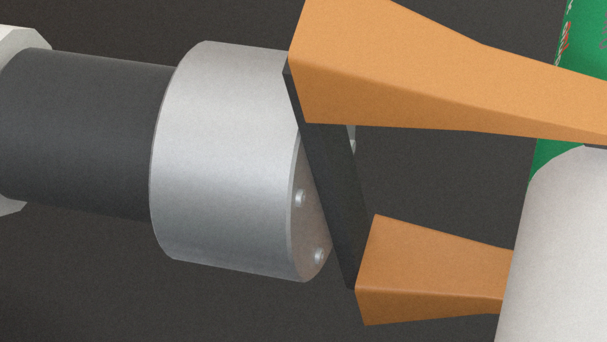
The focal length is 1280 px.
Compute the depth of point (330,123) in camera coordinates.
approx. 0.315 metres
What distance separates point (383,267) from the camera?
approx. 0.399 metres
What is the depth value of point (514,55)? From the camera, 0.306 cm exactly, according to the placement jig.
About 0.306 metres, going by the photo. Is 0.306 cm a typo?
